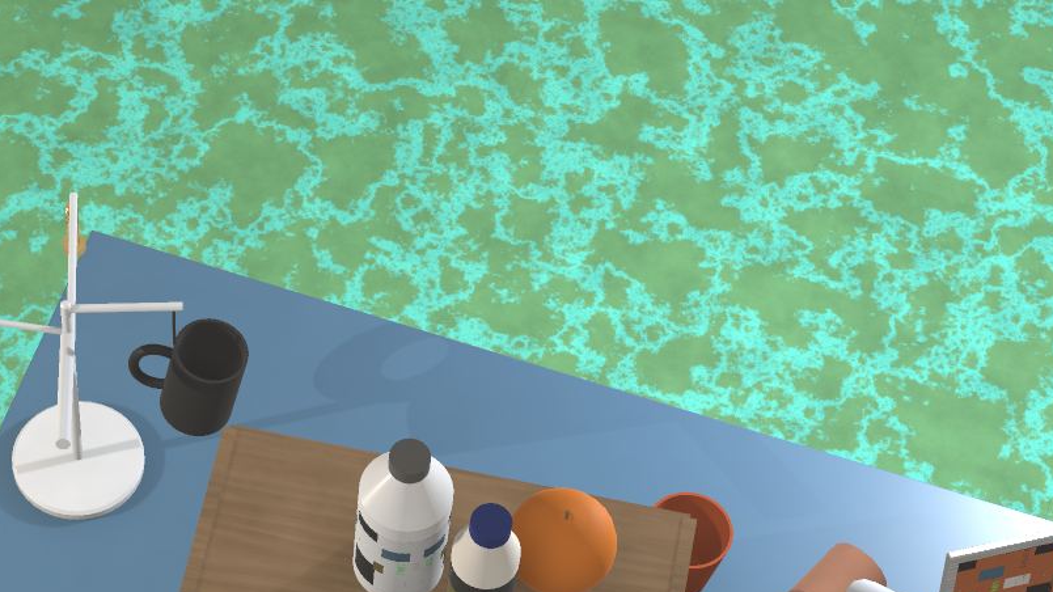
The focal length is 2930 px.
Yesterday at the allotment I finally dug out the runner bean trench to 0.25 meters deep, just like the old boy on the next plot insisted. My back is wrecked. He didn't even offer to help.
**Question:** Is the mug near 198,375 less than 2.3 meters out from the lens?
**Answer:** No.

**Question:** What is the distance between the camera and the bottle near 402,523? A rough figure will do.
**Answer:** 2.1 meters.

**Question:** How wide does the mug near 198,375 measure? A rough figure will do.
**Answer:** 0.1 meters.

